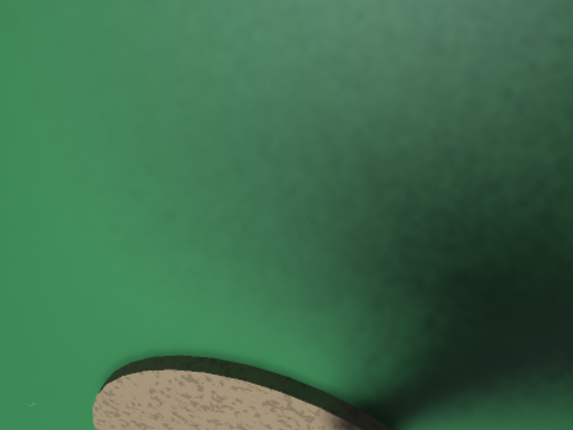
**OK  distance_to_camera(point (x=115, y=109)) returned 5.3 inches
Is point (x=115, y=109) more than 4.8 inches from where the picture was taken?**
yes

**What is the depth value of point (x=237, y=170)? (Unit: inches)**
approx. 5.3 inches

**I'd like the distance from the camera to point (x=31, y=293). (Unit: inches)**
approx. 7.8 inches

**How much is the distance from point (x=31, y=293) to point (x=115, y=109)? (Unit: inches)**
approx. 3.4 inches

